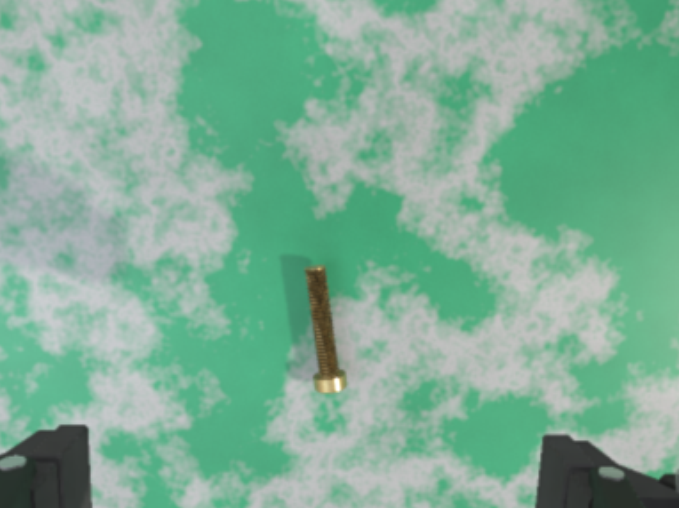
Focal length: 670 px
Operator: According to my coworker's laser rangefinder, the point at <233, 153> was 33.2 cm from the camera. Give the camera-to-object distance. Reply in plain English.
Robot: It's 33.2 cm.
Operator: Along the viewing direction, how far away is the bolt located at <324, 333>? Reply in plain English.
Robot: That's 33.2 cm.
